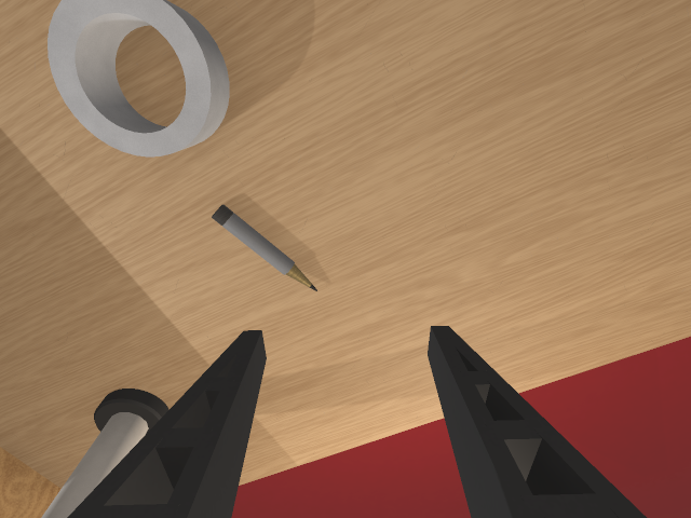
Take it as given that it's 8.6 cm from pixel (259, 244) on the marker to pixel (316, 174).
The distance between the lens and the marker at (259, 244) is 32.7 cm.
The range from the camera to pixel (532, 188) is 32.3 cm.
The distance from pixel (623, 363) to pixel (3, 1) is 221.1 cm.
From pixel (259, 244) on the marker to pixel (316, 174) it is 8.6 cm.
